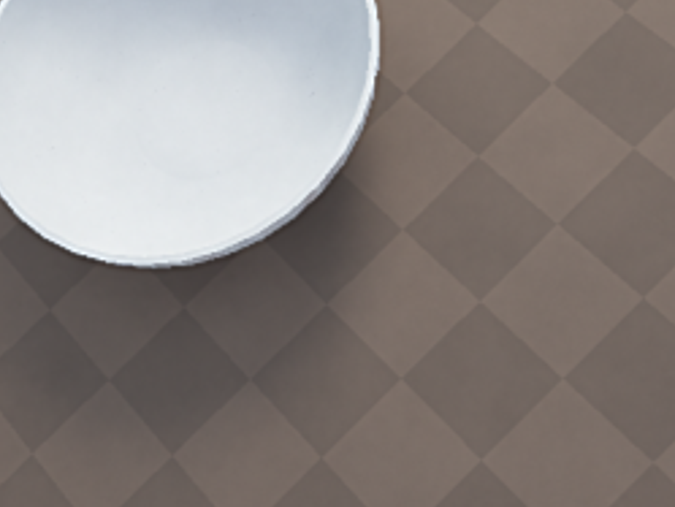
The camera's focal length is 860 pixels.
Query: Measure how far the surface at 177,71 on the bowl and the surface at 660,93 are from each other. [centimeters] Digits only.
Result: 21.4
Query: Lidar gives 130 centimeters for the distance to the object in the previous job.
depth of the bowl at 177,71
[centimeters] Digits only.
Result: 40.4
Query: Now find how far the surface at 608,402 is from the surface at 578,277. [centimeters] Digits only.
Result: 5.1
